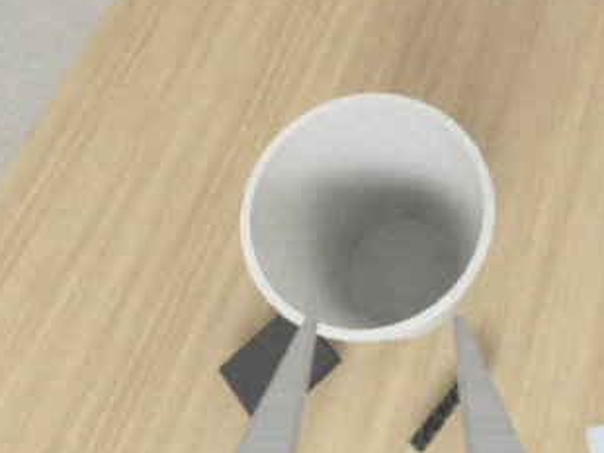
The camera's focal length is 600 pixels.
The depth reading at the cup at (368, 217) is 27.3 centimetres.
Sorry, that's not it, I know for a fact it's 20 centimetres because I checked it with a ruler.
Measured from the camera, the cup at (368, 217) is 20 centimetres away.
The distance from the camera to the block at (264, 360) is 19.7 centimetres.
